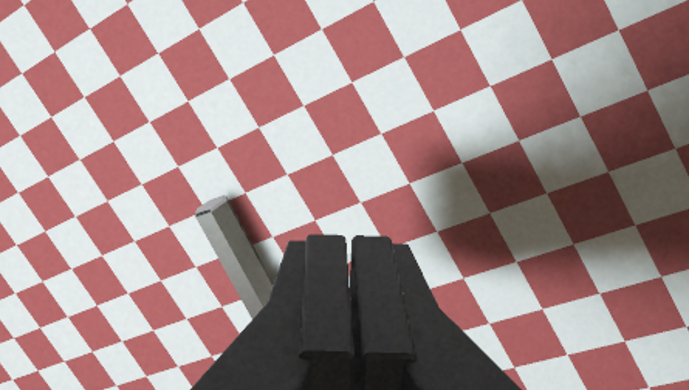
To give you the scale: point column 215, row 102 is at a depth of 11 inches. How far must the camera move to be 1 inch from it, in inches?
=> 10 inches.
